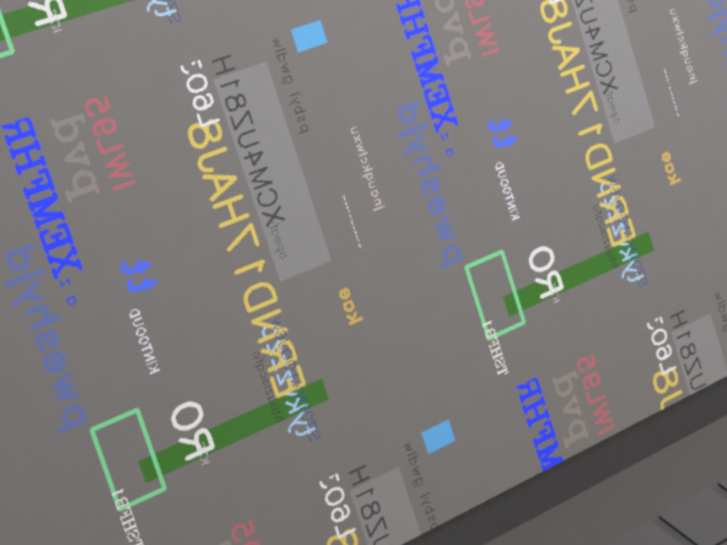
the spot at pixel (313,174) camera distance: 40.7 centimetres.
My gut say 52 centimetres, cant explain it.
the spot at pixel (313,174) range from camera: 40.7 centimetres.
